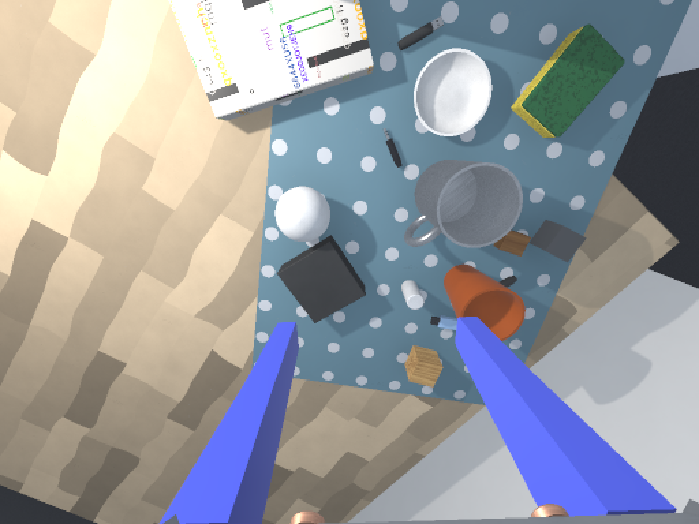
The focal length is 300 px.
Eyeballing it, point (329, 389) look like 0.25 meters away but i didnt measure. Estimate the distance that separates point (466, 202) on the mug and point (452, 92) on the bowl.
0.131 meters.
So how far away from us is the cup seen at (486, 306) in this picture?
0.399 meters.
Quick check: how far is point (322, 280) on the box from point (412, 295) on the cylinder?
0.119 meters.
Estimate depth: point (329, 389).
0.505 meters.
